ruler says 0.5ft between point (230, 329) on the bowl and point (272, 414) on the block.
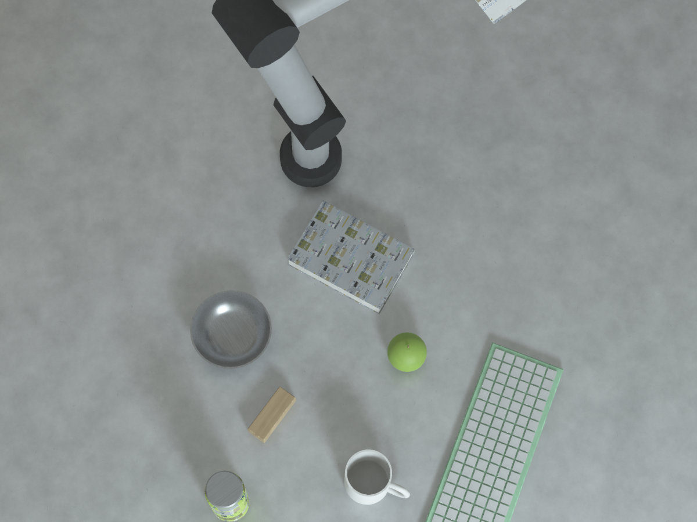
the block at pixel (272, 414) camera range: 6.5ft.
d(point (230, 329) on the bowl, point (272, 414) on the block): 0.5ft.
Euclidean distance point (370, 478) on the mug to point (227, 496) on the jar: 0.8ft.
